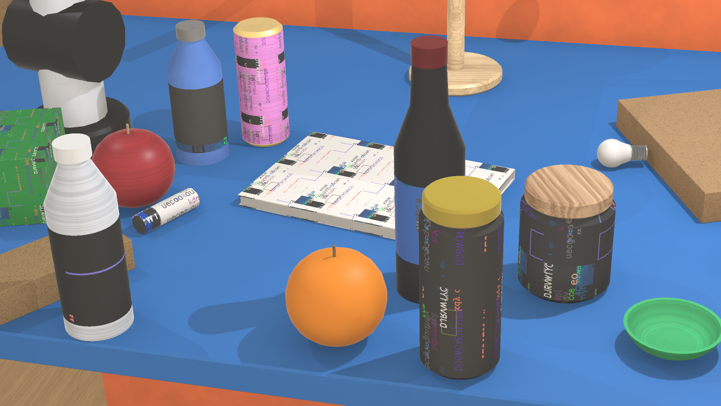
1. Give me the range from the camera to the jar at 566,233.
Around 101.4 cm
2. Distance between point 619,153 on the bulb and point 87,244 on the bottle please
Around 56.7 cm
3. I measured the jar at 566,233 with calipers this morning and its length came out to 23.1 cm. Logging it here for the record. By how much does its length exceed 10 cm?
13.1 cm
